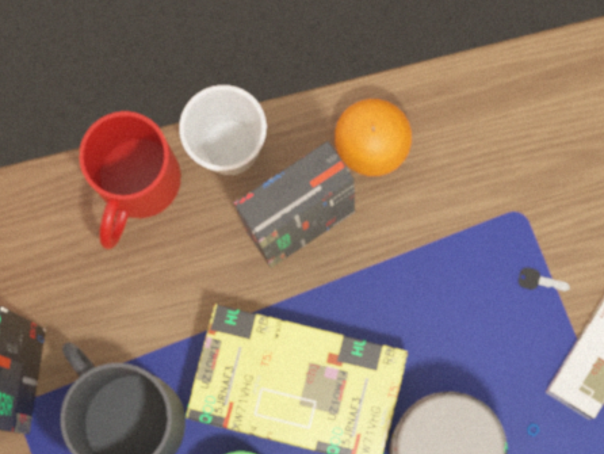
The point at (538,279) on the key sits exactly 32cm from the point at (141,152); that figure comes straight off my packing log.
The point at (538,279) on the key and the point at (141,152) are 32cm apart.
